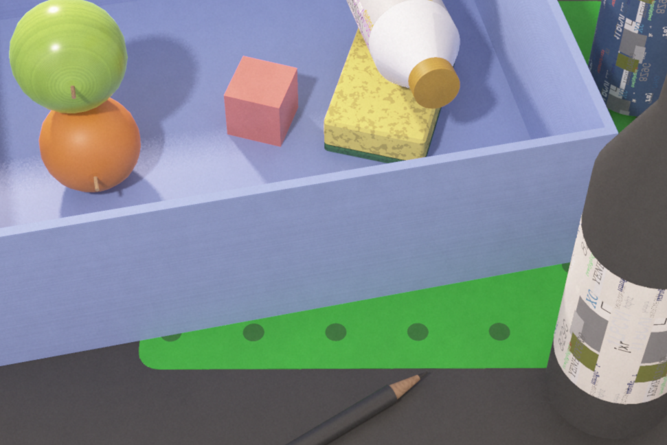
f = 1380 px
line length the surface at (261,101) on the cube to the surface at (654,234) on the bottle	33.5 centimeters.
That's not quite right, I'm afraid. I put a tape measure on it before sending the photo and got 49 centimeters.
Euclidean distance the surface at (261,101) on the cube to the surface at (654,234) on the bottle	49 centimeters.
